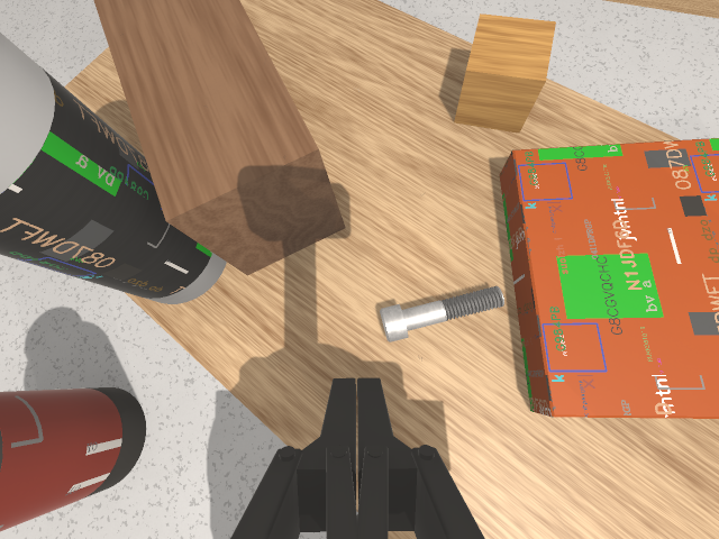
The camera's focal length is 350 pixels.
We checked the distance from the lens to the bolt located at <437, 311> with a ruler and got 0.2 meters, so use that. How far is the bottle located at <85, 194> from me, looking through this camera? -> approx. 0.134 meters
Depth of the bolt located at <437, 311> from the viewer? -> 0.2 meters
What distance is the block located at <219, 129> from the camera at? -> approx. 0.164 meters
